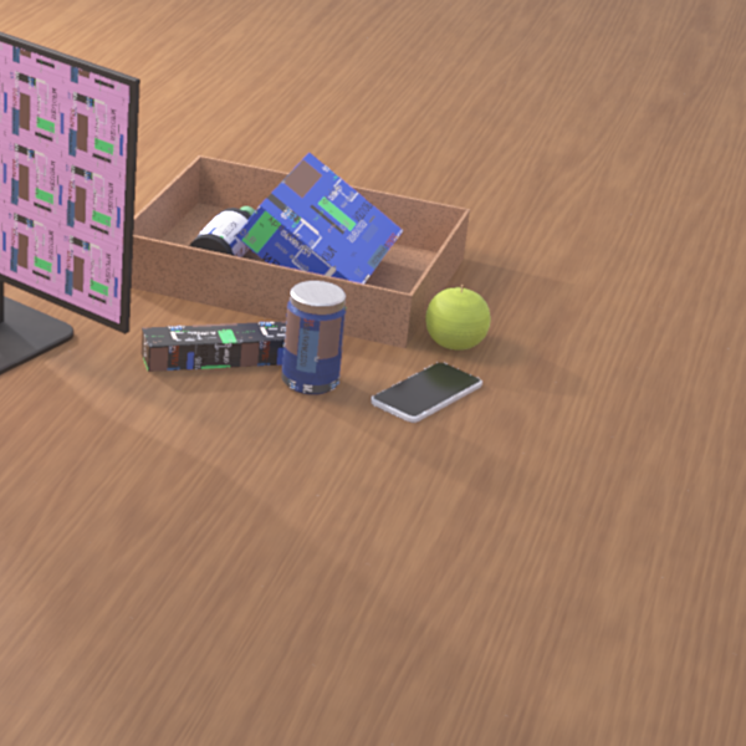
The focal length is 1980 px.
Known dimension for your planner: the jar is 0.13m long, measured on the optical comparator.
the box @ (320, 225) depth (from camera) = 2.5m
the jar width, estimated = 0.07m
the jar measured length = 0.13m
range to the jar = 2.27m
